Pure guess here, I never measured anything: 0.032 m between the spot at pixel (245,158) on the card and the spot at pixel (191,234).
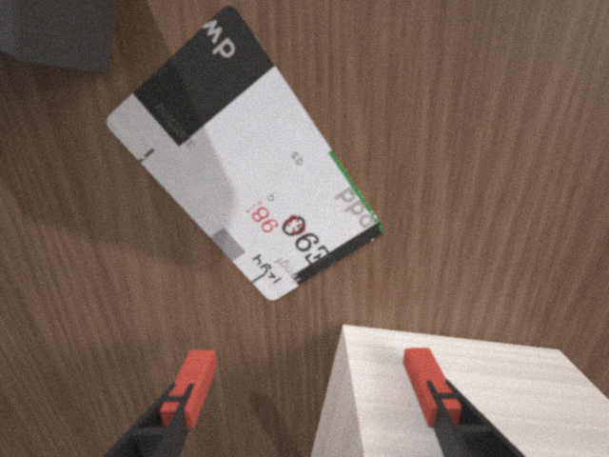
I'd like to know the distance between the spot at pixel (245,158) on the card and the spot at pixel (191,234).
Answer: around 0.036 m
